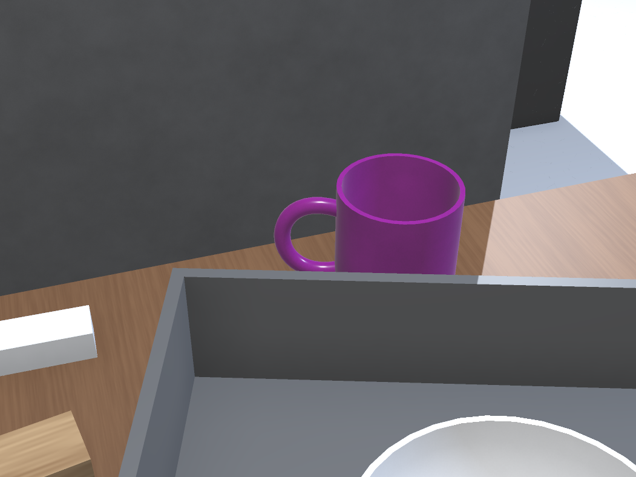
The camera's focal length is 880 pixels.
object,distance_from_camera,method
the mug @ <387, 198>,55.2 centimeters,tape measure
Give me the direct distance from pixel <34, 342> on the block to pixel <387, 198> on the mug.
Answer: 22.6 centimeters
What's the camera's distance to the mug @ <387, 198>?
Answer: 55.2 centimeters
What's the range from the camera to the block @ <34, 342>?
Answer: 49.1 centimeters
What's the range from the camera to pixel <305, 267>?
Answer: 53.8 centimeters
